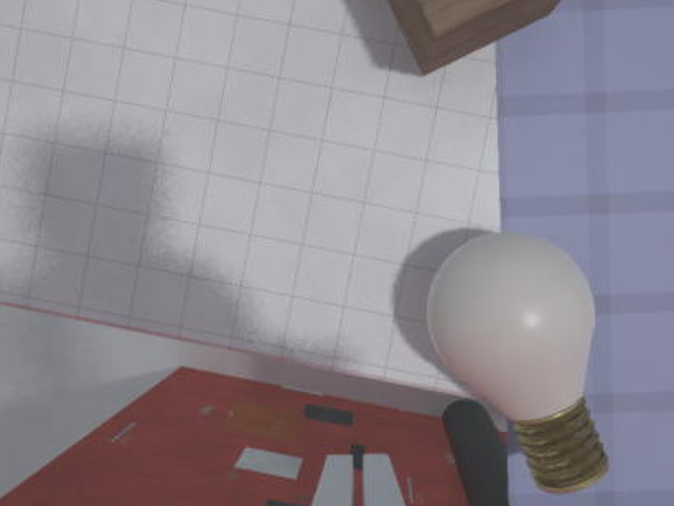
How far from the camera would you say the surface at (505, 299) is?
Approximately 0.183 m
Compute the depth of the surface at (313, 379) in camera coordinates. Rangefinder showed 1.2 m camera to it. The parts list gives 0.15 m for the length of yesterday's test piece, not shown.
1.2 m
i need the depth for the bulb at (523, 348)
Approximately 0.192 m
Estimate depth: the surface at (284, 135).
Approximately 0.249 m
